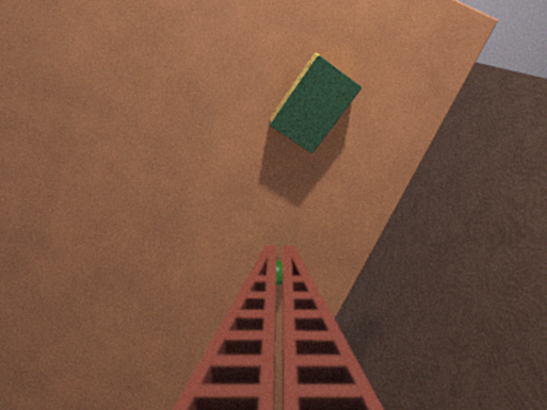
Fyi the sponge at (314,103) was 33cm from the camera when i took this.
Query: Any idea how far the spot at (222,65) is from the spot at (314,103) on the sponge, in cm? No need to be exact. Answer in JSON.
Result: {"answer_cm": 9}
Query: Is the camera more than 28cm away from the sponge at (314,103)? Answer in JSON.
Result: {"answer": true}
